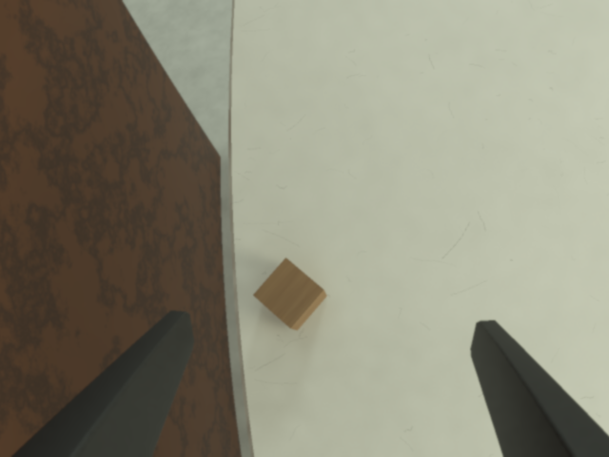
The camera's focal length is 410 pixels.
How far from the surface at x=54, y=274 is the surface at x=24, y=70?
214 mm.
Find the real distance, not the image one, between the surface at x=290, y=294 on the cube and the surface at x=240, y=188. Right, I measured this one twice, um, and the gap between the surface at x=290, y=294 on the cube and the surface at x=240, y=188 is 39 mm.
39 mm.
